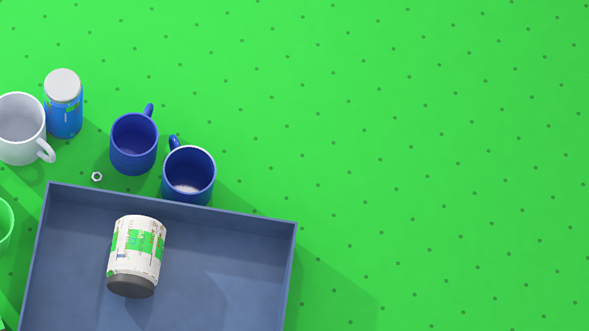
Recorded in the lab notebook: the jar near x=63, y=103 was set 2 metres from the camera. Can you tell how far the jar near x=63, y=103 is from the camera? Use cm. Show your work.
Distance ≈ 200.0 cm (your figure)
There's nothing to calculate: the depth is 200.0 cm.
